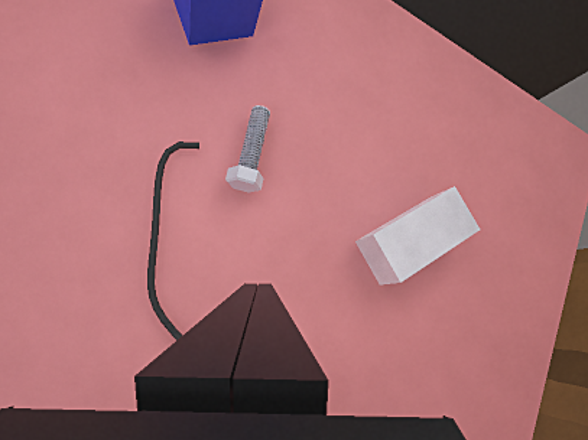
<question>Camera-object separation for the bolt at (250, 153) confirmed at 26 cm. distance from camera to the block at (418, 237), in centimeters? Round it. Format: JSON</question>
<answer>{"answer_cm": 27}</answer>
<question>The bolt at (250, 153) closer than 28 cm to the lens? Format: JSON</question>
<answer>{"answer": true}</answer>
